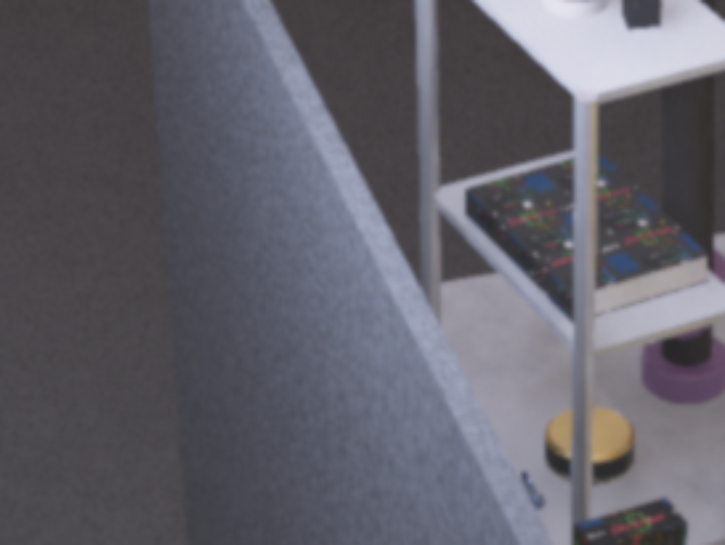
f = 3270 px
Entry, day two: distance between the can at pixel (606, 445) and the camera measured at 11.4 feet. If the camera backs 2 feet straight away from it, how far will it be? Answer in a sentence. It works out to 13.4 feet.
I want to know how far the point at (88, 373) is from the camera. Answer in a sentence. The camera is 17 feet from the point at (88, 373).
